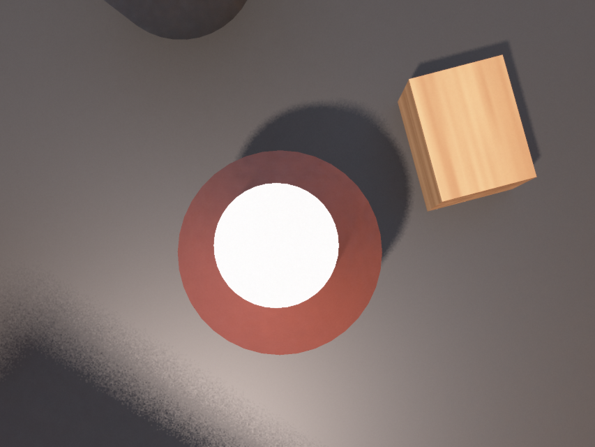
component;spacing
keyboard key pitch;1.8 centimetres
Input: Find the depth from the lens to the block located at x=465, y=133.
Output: 34.7 centimetres
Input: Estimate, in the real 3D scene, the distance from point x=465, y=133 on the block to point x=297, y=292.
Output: 11.9 centimetres
